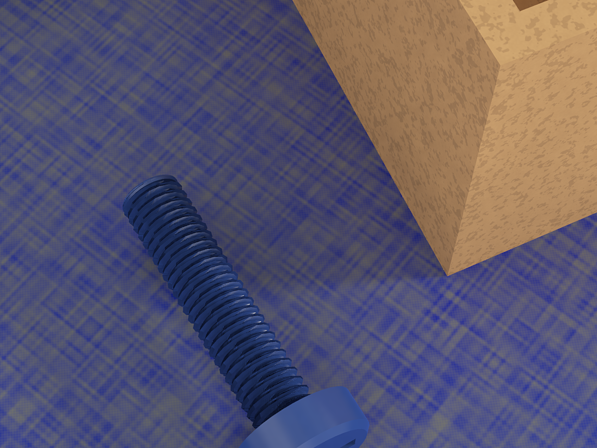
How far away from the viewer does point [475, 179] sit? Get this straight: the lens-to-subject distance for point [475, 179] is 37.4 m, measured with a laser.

Roughly 37.4 cm. The 37.4 m figure must have the wrong number or unit.

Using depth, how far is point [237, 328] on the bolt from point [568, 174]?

10.8 cm

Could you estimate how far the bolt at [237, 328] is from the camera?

39.2 cm

